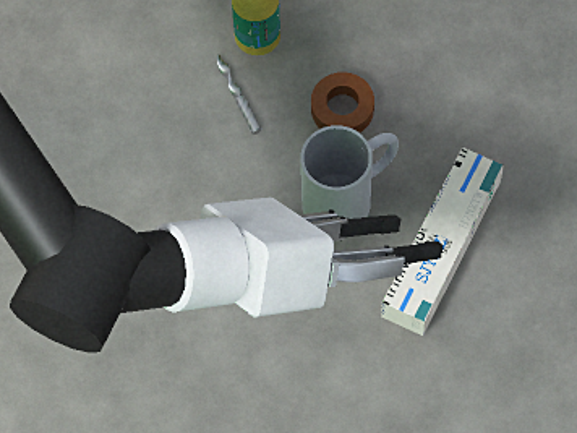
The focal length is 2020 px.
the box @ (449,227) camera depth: 188 centimetres
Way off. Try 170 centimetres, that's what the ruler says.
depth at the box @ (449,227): 170 centimetres
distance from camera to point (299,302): 134 centimetres
